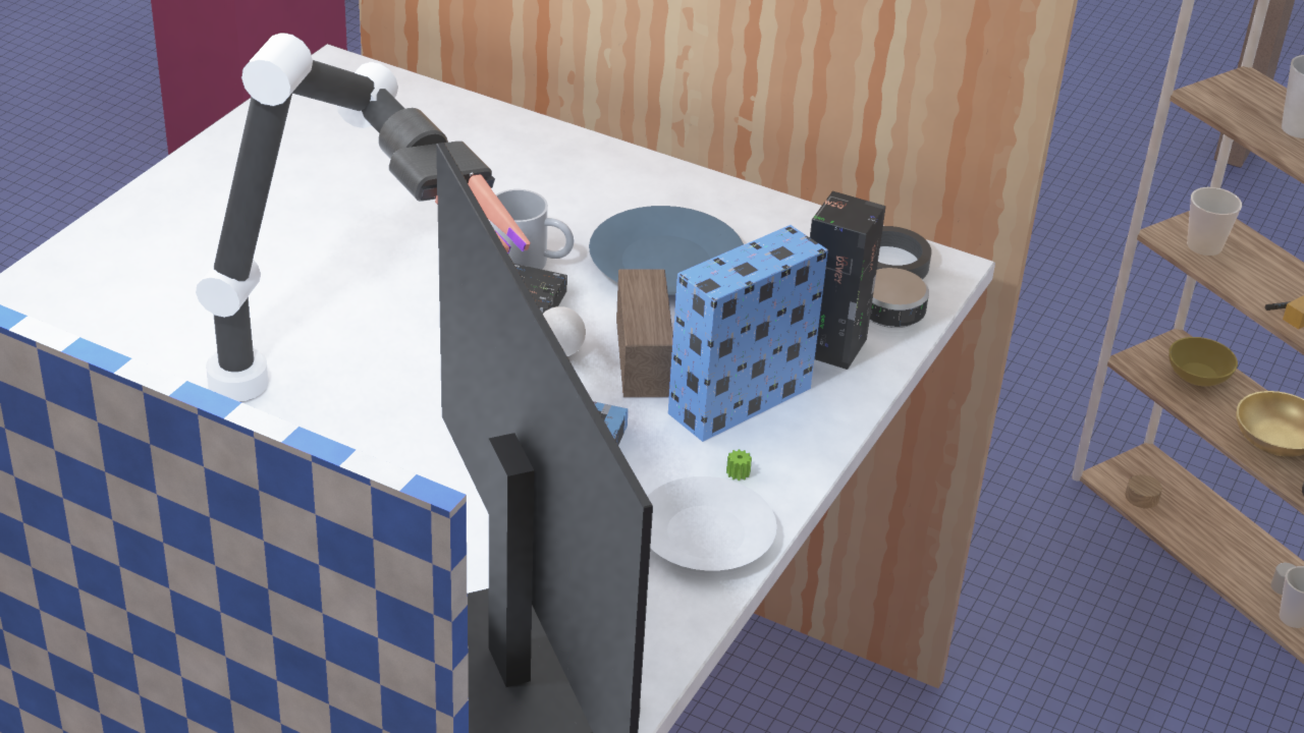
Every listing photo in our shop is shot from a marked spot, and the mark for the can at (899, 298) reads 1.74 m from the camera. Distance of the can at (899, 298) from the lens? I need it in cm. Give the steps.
Depth = 174.0 cm, as given
No estimate is needed, so the answer is 174.0 cm.
